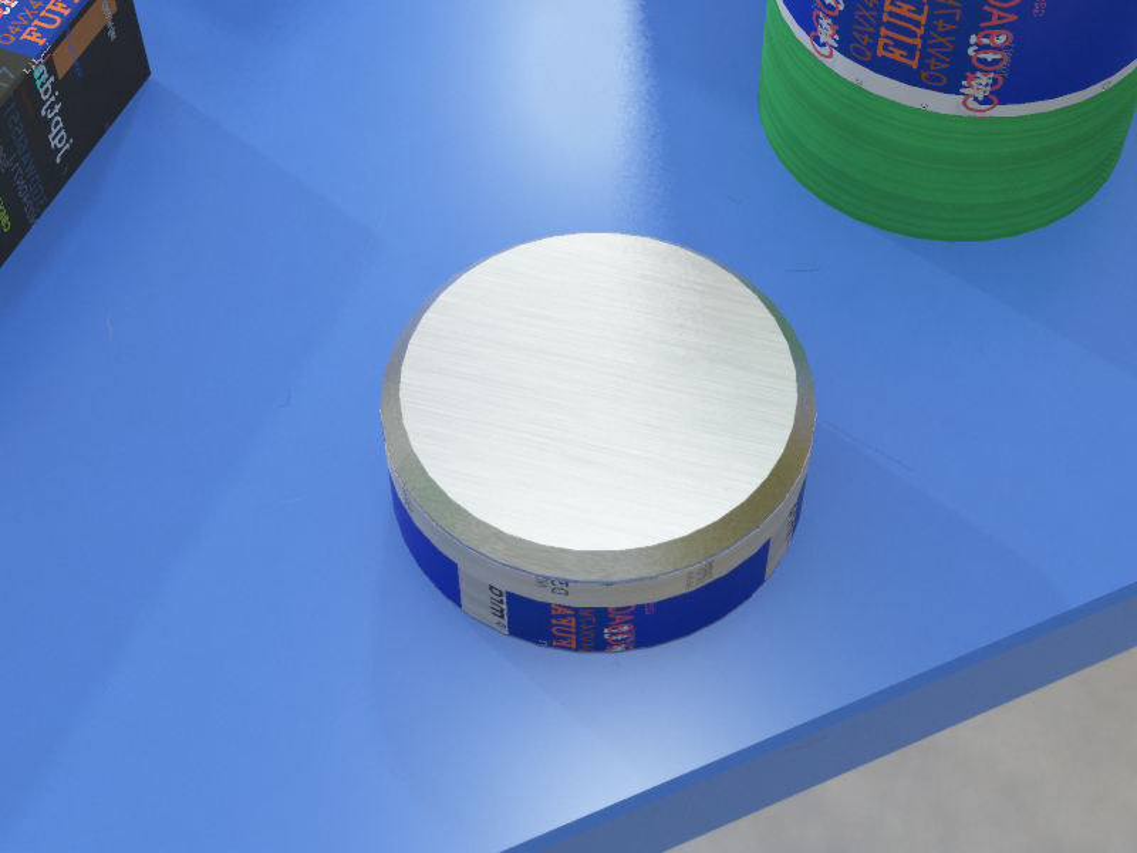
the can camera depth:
37 cm
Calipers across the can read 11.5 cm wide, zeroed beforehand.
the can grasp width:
11.5 cm
